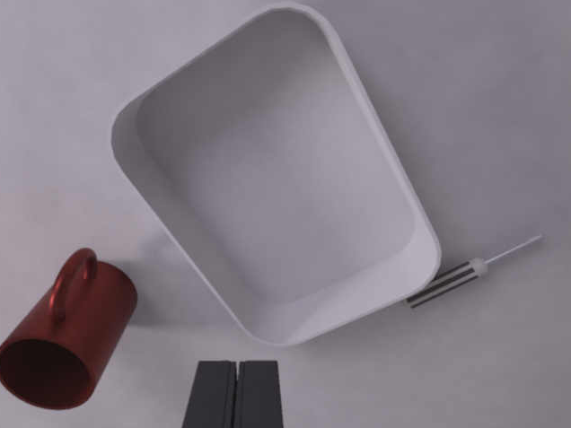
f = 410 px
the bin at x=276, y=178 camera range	0.3 meters
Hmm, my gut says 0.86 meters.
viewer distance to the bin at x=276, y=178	0.3 meters
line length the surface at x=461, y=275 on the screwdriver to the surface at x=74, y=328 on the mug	0.29 meters
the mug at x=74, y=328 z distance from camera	0.27 meters
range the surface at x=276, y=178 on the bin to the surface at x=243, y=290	0.1 meters
